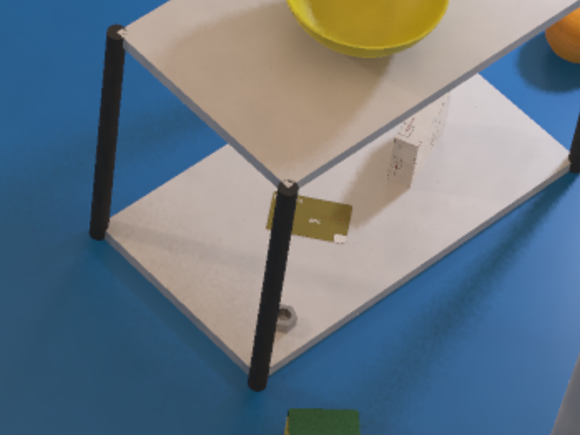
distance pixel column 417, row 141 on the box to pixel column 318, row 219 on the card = 13 centimeters
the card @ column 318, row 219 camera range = 352 centimeters
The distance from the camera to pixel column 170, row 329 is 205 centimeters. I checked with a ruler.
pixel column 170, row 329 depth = 205 centimeters
